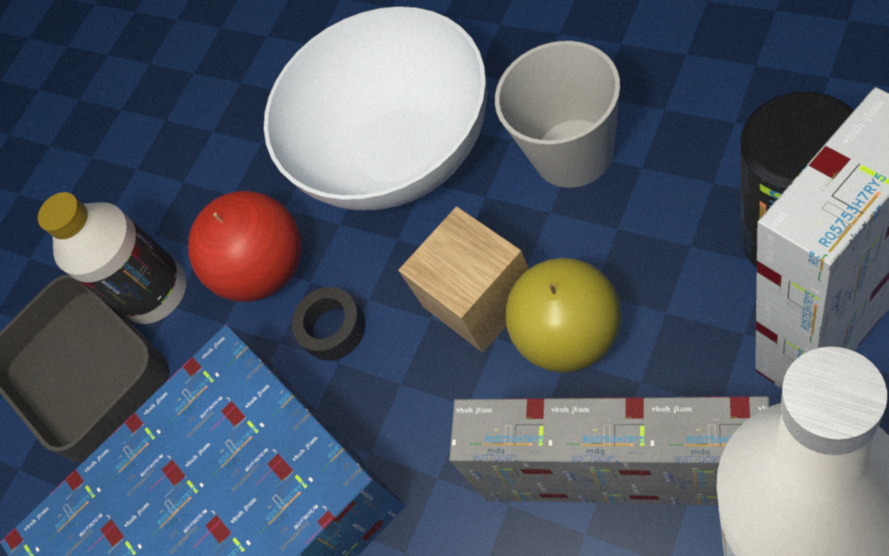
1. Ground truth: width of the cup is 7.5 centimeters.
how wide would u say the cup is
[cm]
7.5cm
